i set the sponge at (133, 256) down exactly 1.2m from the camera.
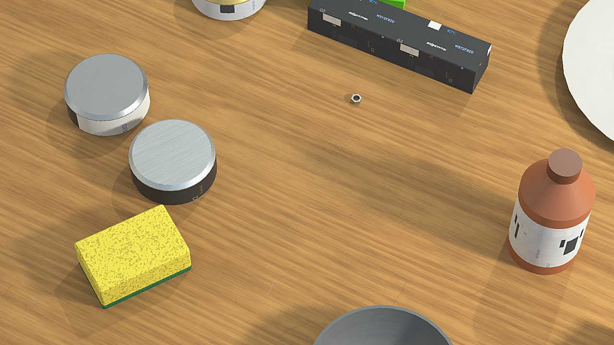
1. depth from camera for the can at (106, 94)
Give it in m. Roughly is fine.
It's 1.3m away.
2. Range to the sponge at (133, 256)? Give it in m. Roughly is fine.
1.2m.
